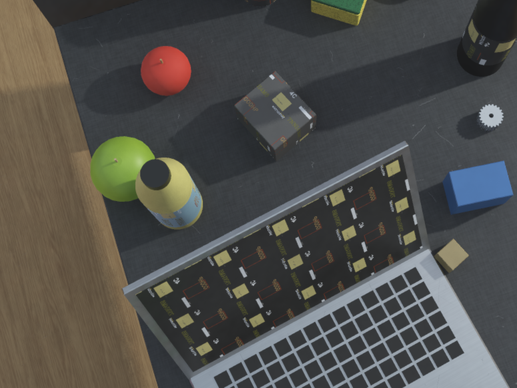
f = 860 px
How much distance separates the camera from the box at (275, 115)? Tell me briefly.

The z-distance from the camera to the box at (275, 115) is 100.7 cm.

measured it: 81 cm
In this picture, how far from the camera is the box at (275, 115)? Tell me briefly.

The distance between the lens and the box at (275, 115) is 81 cm.

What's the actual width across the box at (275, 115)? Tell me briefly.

Measured across, the box at (275, 115) comes to 6.7 cm.

